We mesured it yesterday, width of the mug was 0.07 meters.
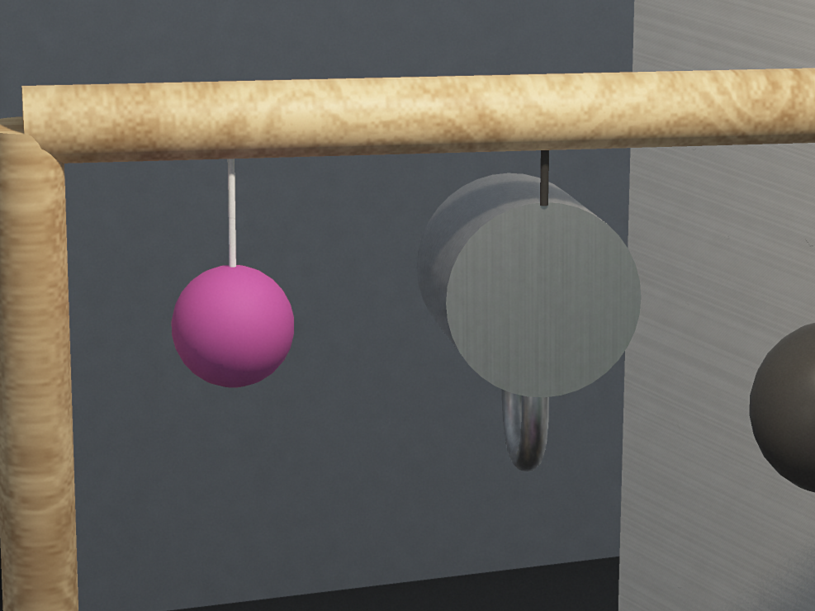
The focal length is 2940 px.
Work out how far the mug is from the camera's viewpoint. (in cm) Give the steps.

Physical span ≈ 7.0 cm (given)
Edges: (457, 350), (630, 255)
Span in pixels = √((630 − 457)² + (350 − 255)²) = 197 px
Depth = focal length × physical span / span in pixels = 2940 × 7.0 / 197 = 104.5 cm
